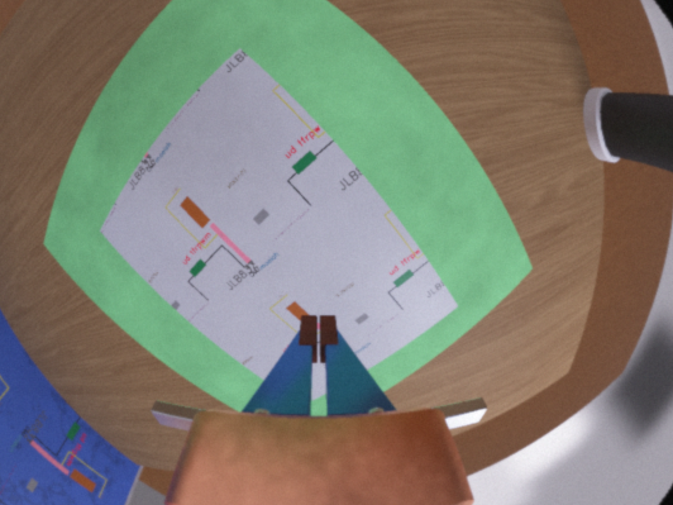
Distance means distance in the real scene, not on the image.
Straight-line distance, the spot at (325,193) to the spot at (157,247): 15.5 cm.
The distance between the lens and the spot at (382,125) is 18 cm.
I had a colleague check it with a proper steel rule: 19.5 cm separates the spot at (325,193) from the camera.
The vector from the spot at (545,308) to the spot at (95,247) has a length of 52.9 cm.
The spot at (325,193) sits 19.5 cm from the camera.
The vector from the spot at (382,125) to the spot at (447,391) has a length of 32.3 cm.
